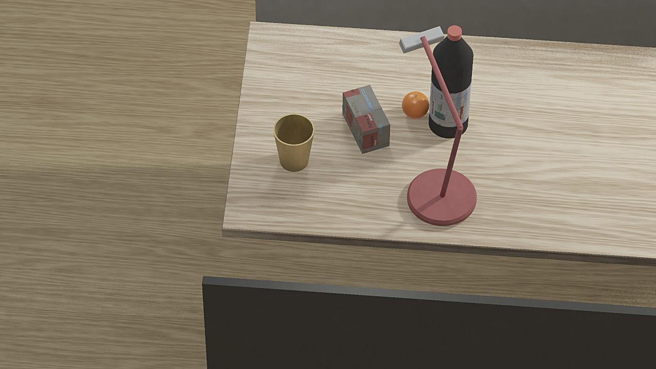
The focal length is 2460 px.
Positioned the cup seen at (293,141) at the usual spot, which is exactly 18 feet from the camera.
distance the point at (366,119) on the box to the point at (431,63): 1 foot
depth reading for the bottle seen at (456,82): 18 feet
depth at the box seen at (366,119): 18 feet
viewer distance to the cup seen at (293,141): 18 feet
